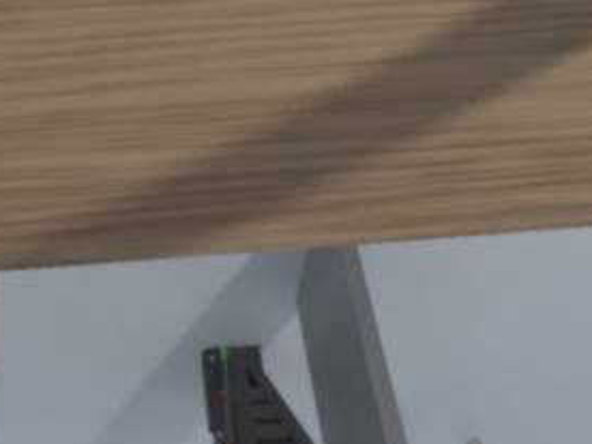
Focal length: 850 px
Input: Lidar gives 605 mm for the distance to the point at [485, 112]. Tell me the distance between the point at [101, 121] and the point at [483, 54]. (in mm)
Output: I get 250 mm.
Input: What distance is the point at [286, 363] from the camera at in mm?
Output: That's 3472 mm.
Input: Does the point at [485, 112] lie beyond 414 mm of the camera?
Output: yes
